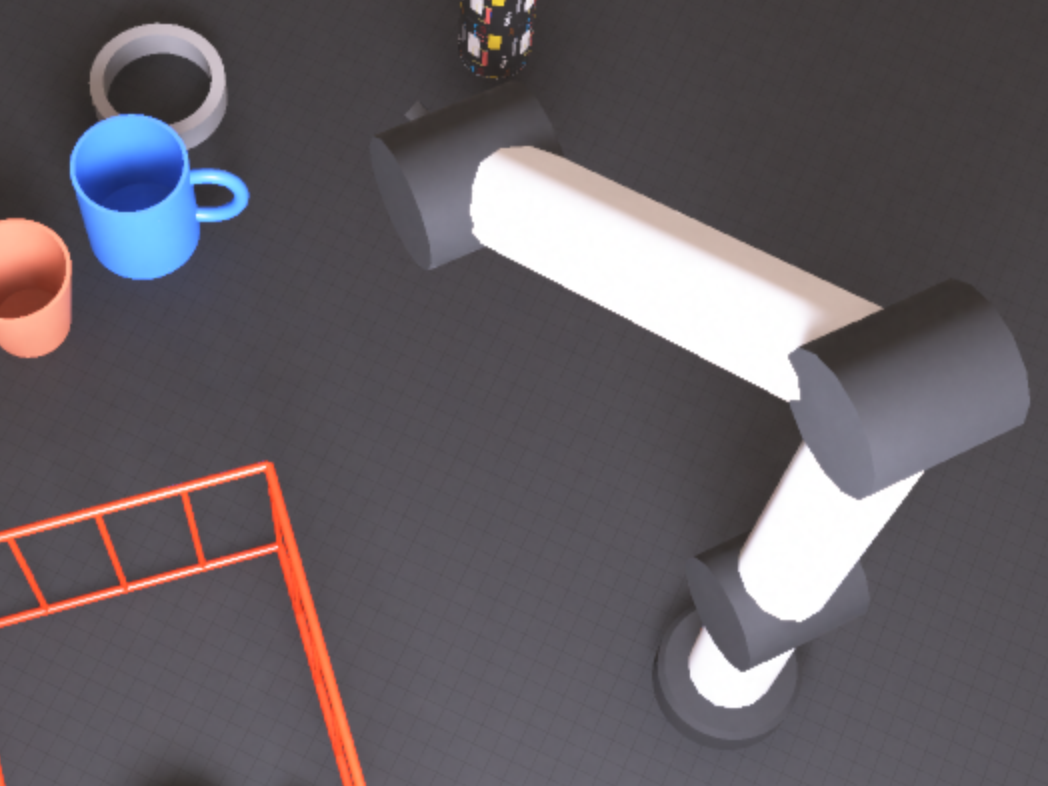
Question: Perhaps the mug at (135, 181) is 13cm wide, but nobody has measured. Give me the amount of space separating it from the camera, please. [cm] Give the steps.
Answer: Actual span ≈ 10.4 cm
Opposite edges: (90, 131), (194, 247)
Span in the image = √((194 − 90)² + (247 − 131)²) = 156 px
Focal length ≈ 2000 px
Distance from the camera = focal length × actual span ÷ span in the image = 2000 × 10.4 ÷ 156 = 133.3 cm
